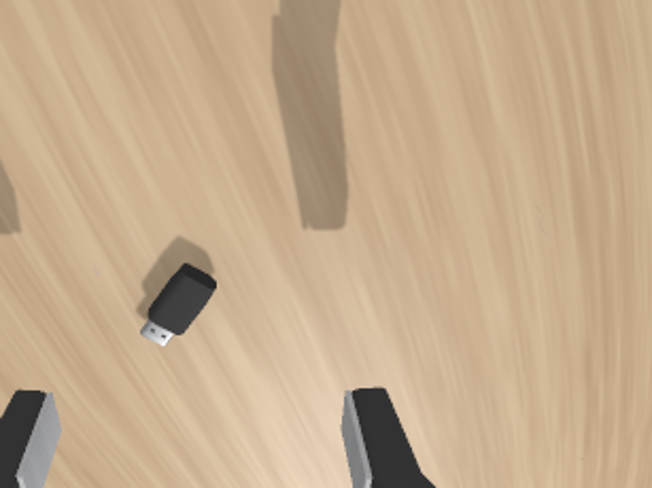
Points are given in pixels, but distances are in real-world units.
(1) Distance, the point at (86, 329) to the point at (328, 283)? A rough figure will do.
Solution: Around 0.07 meters, point to point.
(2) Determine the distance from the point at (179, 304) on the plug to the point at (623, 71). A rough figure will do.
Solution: The distance is about 0.13 meters.
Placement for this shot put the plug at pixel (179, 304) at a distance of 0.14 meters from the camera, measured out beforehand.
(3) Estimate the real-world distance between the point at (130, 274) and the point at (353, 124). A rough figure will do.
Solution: 0.06 meters
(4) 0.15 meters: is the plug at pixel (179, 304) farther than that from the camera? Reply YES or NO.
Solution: NO
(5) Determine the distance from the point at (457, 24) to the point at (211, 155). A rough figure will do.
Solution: I get 0.06 meters.
